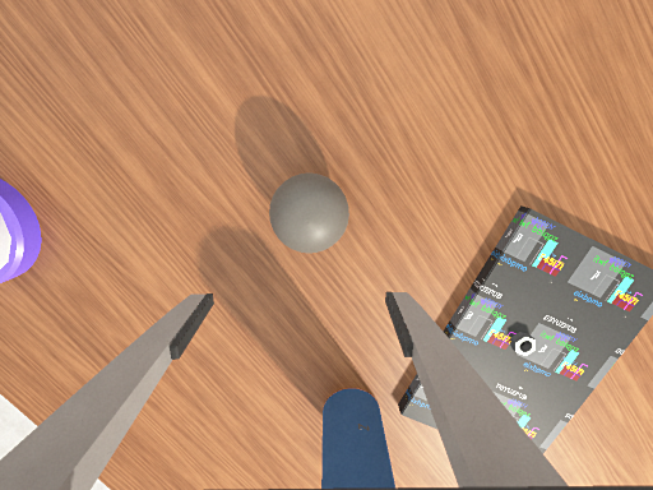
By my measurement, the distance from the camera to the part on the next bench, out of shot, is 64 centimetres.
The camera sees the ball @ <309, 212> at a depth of 22 centimetres.
